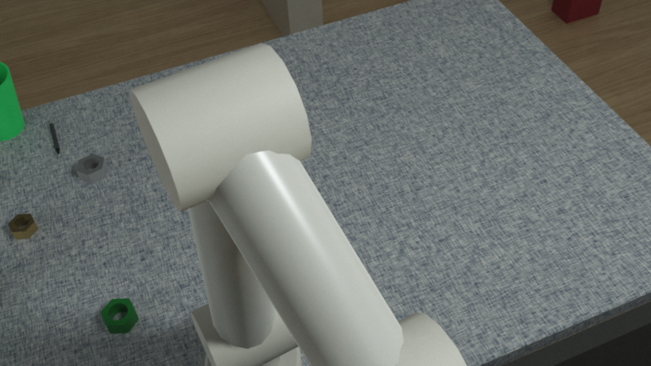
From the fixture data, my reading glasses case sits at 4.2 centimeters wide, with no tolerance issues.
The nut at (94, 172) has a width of 4.3 centimeters.
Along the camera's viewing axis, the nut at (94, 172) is 107.4 centimeters out.
